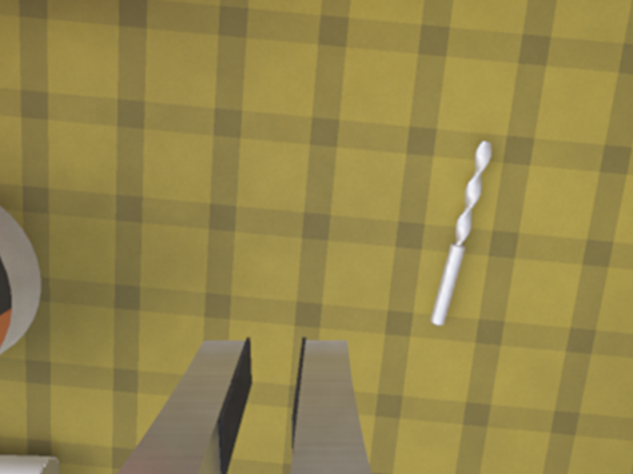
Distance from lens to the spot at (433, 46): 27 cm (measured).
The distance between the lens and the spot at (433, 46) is 27 cm.
